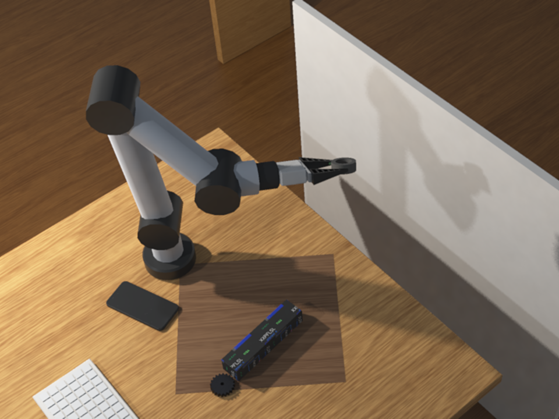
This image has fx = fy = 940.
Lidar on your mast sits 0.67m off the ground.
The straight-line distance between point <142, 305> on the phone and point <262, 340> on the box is 0.28m.
